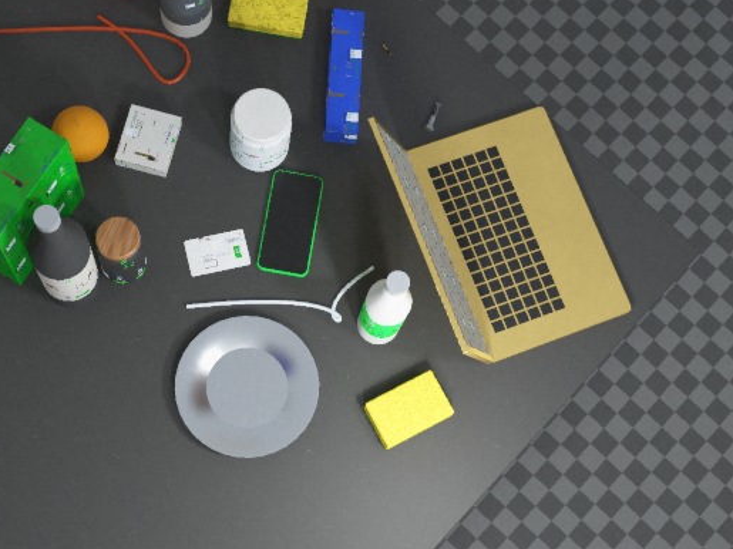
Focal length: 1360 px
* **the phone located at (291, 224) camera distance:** 1.96m
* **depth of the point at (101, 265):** 1.87m
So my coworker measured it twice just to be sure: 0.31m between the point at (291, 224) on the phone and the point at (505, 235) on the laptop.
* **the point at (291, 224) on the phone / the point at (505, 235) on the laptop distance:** 0.31m
